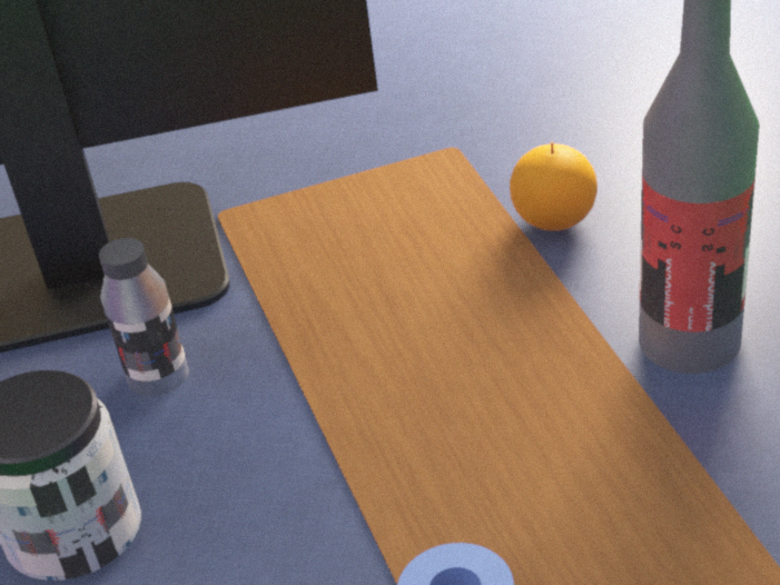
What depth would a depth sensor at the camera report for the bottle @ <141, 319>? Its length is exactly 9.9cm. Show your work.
Actual size = 9.9 cm, as given
Edge pixels: (117, 239), (163, 393)
Size in pixels = √((163 - 117)² + (393 - 239)²) = 161 px
Focal length ≈ 1380 px
Depth = focal length × actual size / size in pixels = 1380 × 9.9 / 161 = 84.9 cm
